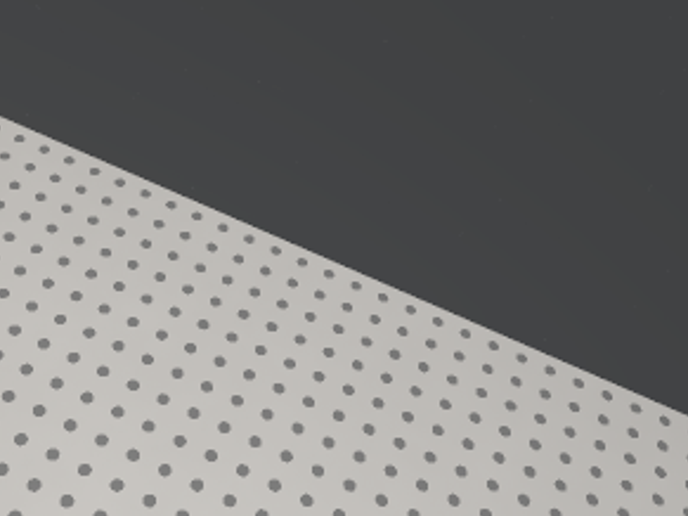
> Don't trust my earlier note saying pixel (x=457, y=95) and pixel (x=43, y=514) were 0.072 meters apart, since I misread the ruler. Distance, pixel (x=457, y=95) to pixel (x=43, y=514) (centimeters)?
157.6cm
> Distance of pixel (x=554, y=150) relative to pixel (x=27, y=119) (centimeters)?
114.8cm
